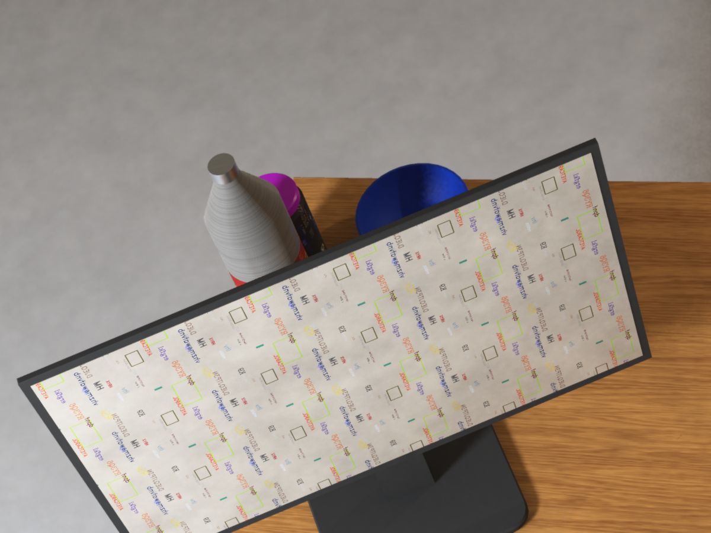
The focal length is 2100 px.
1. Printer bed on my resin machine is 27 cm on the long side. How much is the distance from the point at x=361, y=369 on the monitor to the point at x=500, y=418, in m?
My estimate is 0.21 metres.
